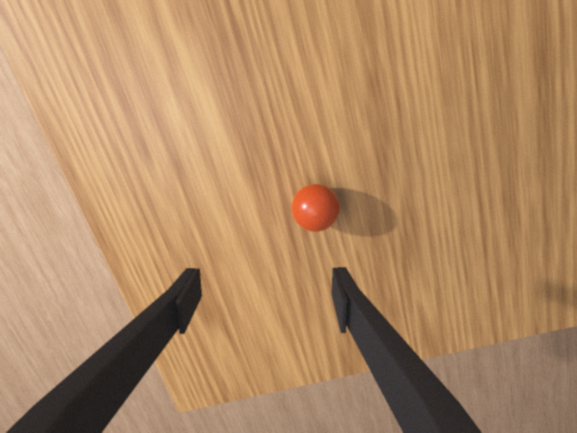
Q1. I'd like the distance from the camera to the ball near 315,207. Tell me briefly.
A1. 26.5 cm or so.

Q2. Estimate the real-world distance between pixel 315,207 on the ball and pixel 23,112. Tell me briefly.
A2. I'd say 108.9 cm.

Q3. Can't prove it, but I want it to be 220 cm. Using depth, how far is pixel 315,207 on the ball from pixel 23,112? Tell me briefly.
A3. About 108.9 cm, straight-line.

